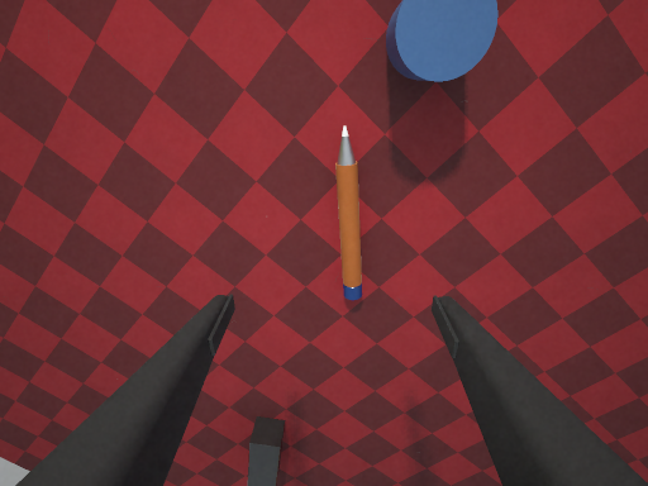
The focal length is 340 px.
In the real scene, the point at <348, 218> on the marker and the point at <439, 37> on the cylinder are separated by 11.1 cm, point to point.
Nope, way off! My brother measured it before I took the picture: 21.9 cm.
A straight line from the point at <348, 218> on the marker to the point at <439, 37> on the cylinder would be 21.9 cm long.
